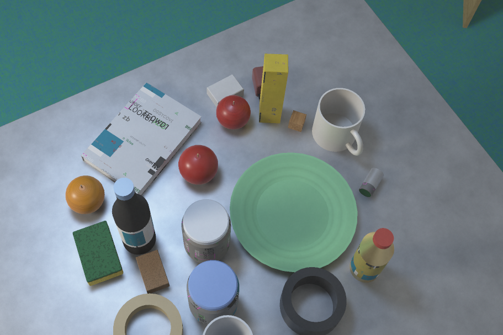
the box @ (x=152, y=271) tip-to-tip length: 7 cm.
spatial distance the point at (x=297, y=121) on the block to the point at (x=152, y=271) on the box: 39 cm.
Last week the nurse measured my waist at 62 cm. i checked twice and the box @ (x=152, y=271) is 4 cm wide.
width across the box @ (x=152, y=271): 4 cm.
